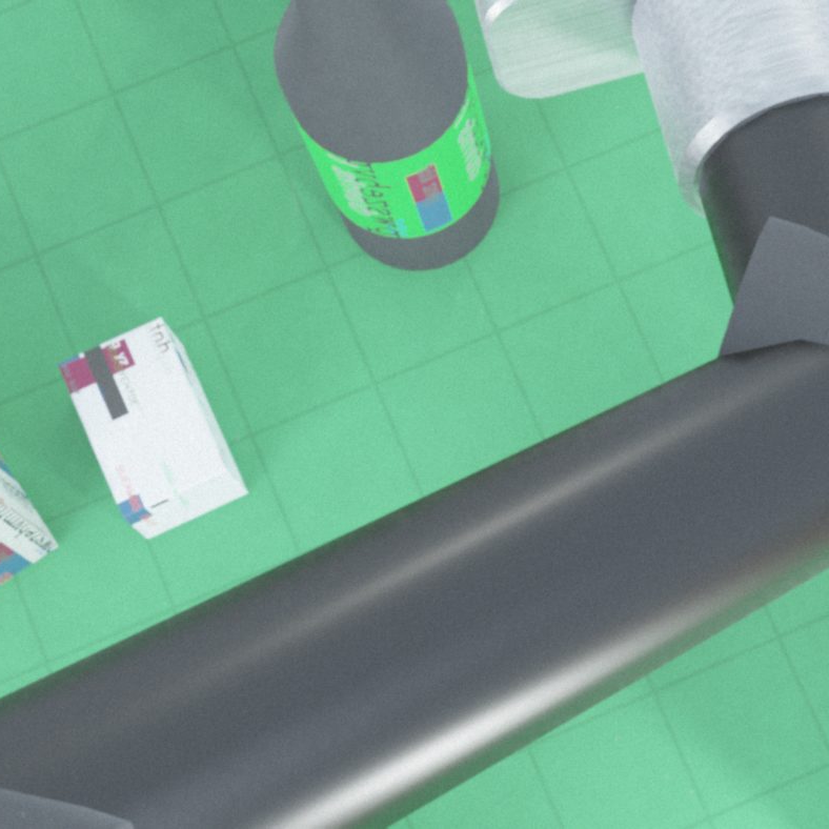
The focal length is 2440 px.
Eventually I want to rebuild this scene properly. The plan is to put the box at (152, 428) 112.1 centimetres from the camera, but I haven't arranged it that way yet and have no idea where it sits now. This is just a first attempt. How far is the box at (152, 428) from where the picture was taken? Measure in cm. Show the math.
Real span ≈ 4.2 cm
Endpoints: (96, 453), (207, 404)
Span in pixels = √((207 − 96)² + (453 − 404)²) = 121 px
Distance from the camera = focal length × real span ÷ span in pixels = 2440 × 4.2 ÷ 121 = 84.7 cm
